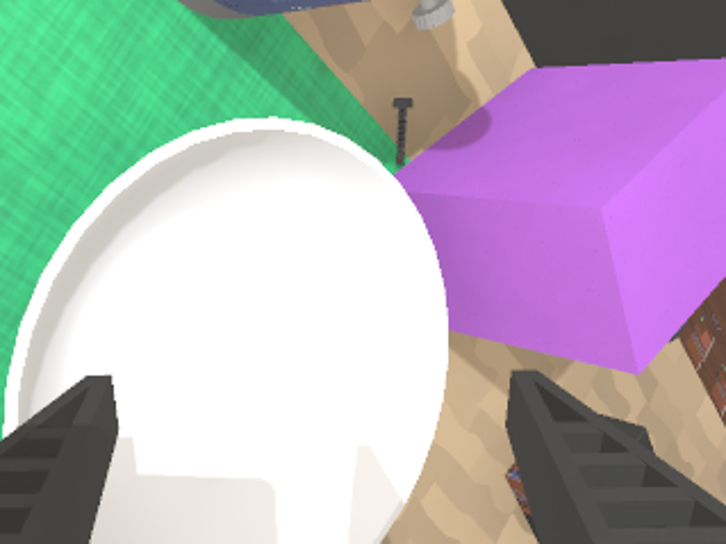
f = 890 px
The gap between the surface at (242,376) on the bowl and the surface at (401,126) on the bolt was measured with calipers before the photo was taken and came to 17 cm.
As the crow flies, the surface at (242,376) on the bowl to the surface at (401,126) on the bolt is 17 cm.
